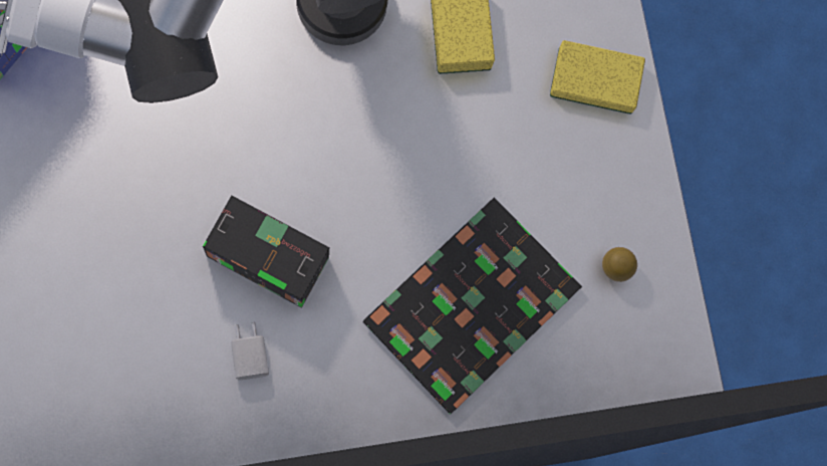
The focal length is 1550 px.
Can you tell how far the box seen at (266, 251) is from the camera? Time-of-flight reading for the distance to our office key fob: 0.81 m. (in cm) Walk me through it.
Real span ≈ 12.9 cm
Endpoints: (215, 223), (318, 279)
Apparent span = √((318 - 215)² + (279 - 223)²) = 117 px
Depth = focal length × real span / apparent span = 1550 × 12.9 / 117 = 170.9 cm
